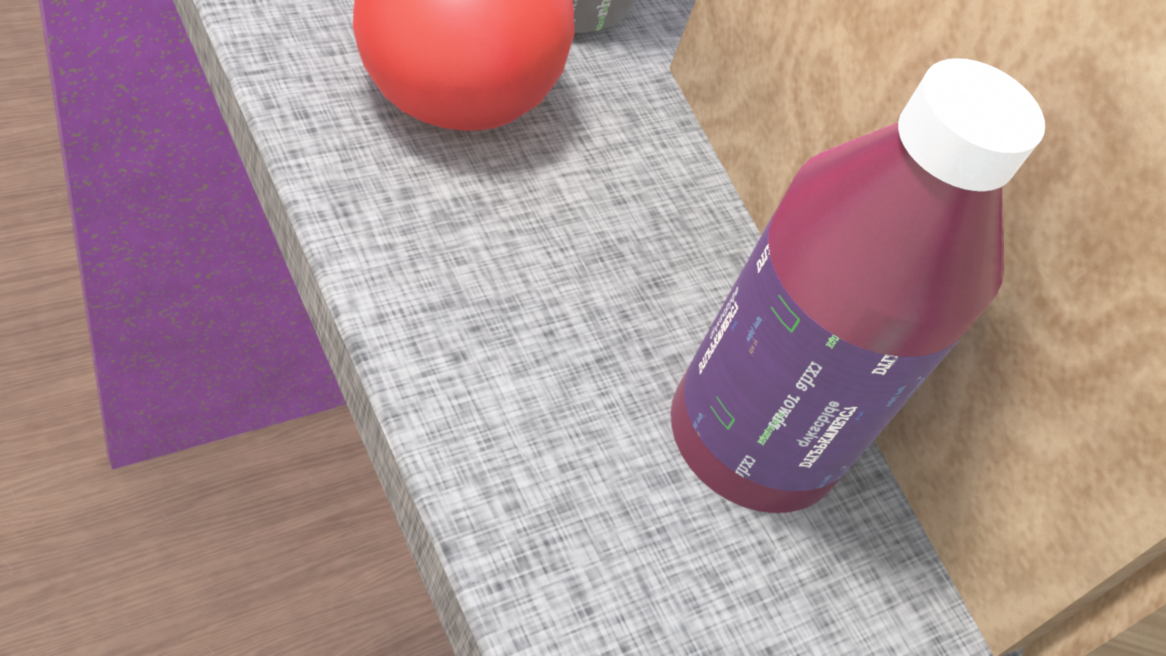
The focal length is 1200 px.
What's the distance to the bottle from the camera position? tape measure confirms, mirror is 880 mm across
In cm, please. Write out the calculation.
Actual size ~ 5.8 cm
Edge pixels: (775, 211), (946, 355)
Size in pixels = sqrt((946 - 775)**2 + (355 - 211)**2) = 224 px
Distance = focal length * actual size / size in pixels = 1200 * 5.8 / 224 = 31.1 cm
